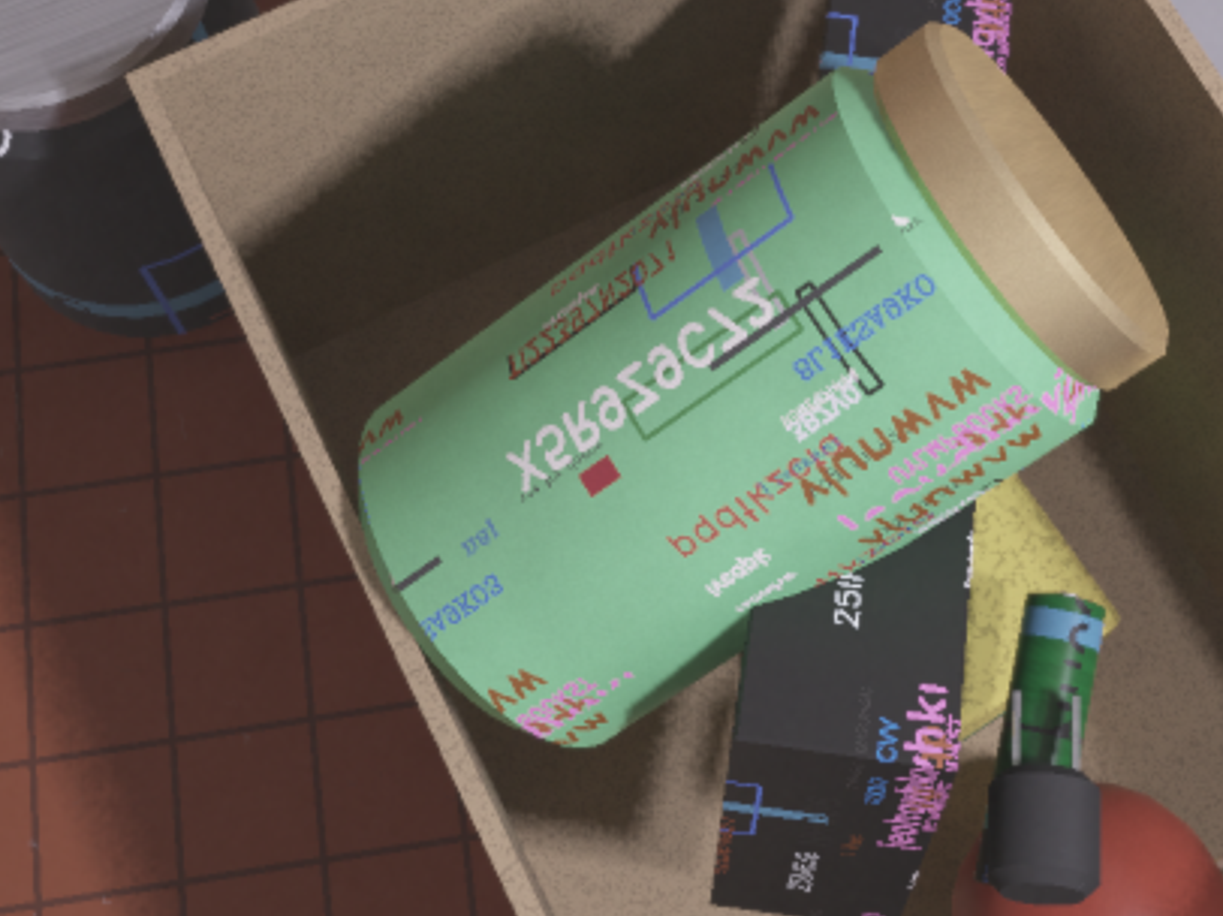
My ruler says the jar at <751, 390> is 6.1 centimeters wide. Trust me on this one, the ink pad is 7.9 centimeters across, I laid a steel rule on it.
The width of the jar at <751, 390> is 6.1 centimeters.
